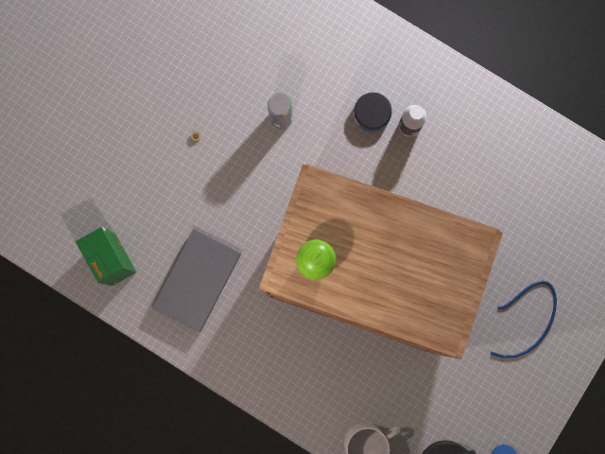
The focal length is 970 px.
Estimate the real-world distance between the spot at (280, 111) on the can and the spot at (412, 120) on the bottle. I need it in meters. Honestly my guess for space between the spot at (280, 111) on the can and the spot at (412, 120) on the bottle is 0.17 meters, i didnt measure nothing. ~0.28 meters
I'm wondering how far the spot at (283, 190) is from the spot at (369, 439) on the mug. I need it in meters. ~0.58 meters
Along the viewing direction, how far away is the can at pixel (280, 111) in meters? ~2.06 meters
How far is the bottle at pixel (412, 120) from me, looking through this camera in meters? ~2.07 meters
